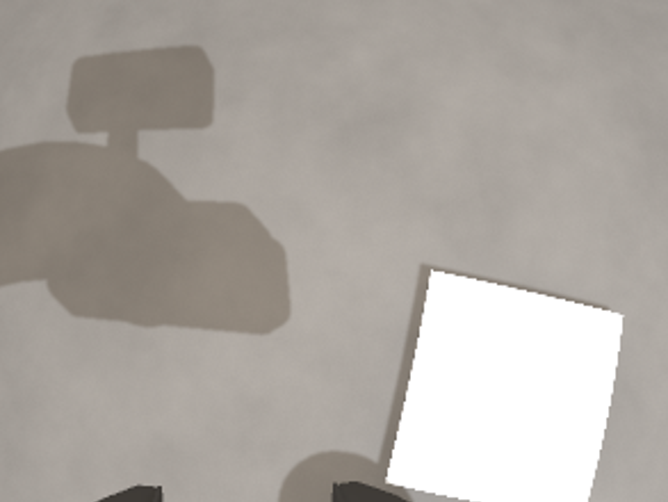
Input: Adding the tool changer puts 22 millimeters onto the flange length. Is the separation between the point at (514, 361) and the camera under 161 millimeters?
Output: No.
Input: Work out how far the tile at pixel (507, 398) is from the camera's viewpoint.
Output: 202 millimeters.
